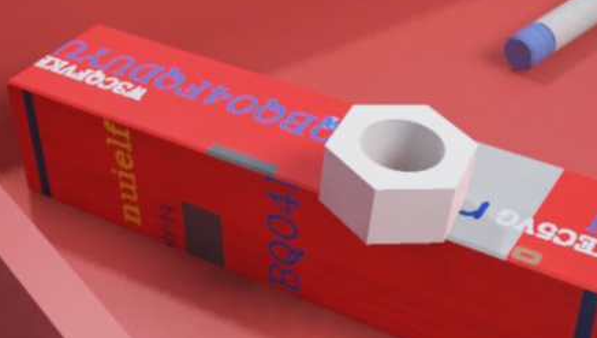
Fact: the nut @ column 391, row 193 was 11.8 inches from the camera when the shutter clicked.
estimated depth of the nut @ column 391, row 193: 11.8 inches.
